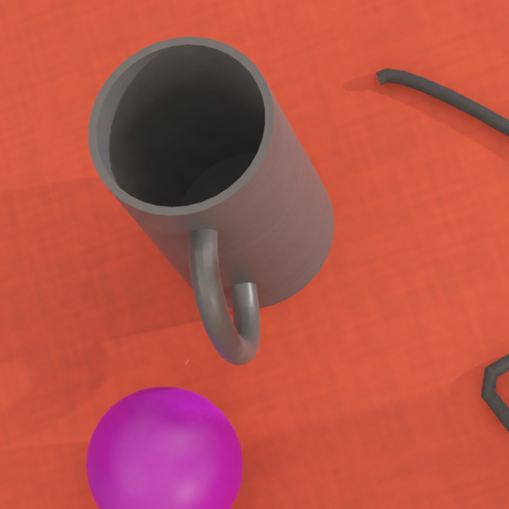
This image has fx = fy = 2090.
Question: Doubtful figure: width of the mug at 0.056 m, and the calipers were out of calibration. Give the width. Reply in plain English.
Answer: About 0.062 m across.

